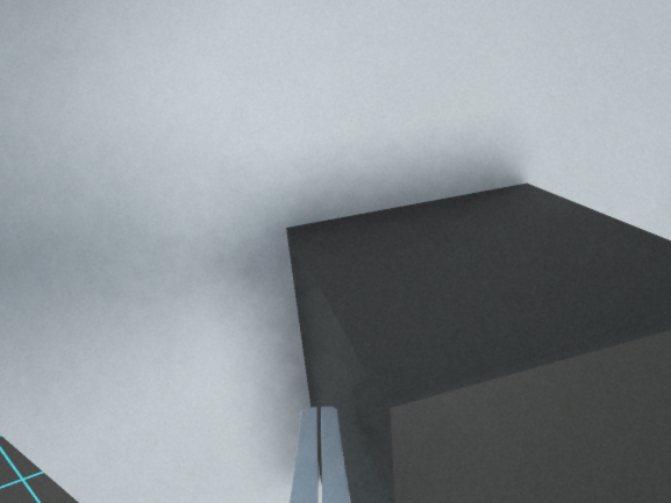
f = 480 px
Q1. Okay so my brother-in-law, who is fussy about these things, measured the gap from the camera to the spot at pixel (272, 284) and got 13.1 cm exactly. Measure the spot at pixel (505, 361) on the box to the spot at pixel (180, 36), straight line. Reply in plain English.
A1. From the spot at pixel (505, 361) on the box to the spot at pixel (180, 36) it is 9 cm.

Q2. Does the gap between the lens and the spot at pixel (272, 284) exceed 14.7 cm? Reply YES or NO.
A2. NO

